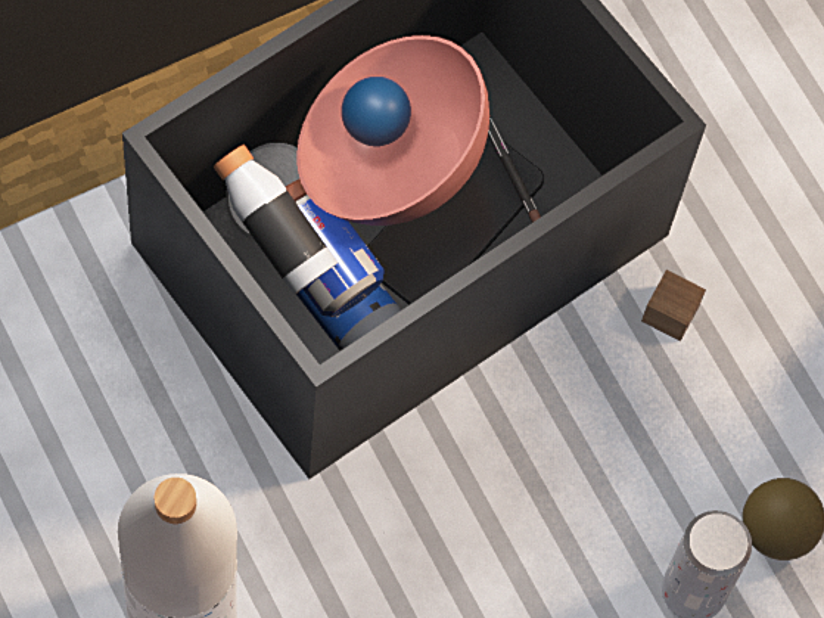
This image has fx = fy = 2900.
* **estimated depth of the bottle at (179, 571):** 2.11 metres.
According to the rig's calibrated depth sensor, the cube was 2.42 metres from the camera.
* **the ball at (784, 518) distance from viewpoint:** 2.32 metres.
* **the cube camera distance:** 2.42 metres.
